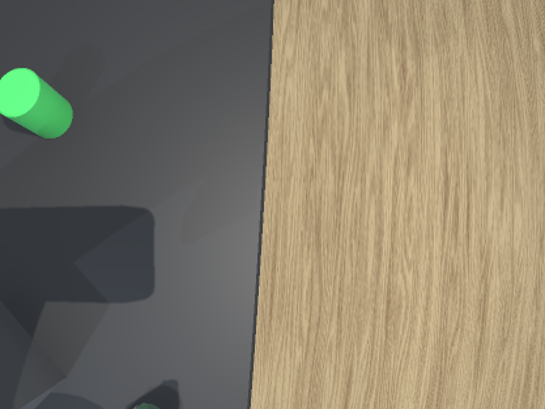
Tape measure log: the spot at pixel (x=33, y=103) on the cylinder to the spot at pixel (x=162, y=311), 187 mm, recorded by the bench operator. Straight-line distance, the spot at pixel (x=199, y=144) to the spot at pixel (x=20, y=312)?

207 mm

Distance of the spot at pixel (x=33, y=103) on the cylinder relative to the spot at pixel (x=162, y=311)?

187 mm

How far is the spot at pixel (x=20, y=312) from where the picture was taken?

358 mm

